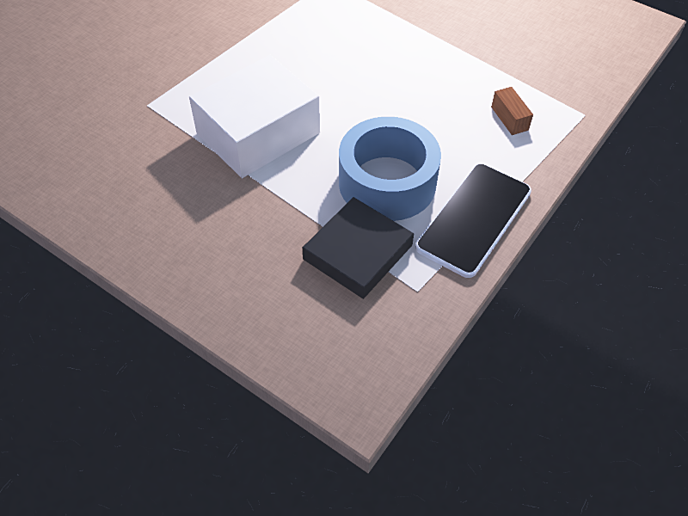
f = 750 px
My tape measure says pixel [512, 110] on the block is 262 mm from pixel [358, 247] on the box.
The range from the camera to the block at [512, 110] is 859 mm.
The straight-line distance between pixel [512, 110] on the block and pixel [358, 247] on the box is 262 mm.
